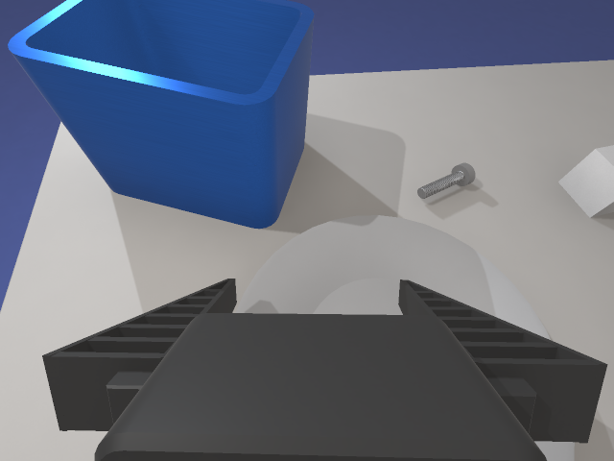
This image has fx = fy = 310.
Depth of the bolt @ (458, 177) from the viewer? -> about 0.212 m
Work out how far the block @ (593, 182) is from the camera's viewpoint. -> about 0.208 m
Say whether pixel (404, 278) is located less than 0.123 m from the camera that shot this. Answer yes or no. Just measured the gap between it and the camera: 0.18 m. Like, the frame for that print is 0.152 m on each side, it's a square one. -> no
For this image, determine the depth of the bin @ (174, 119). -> about 0.136 m
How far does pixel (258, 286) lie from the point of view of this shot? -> about 0.16 m
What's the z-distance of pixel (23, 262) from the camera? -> about 0.176 m
